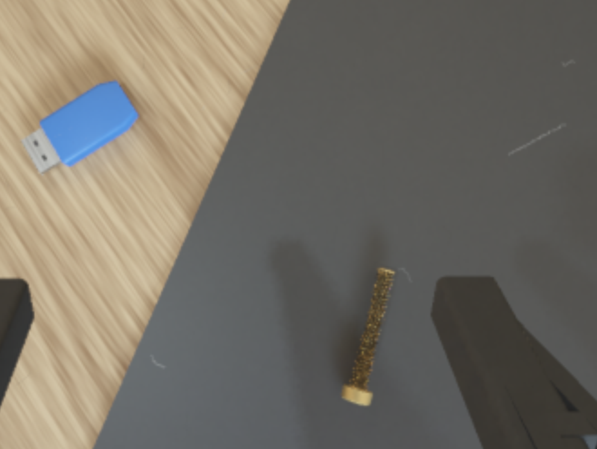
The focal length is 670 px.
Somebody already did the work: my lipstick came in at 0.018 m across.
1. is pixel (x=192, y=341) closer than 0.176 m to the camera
no
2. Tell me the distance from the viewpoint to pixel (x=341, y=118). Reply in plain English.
Close to 0.233 m.
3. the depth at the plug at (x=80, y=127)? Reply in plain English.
The camera is 0.225 m from the plug at (x=80, y=127).
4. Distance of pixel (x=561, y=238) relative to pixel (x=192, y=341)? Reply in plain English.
Roughly 0.126 m.
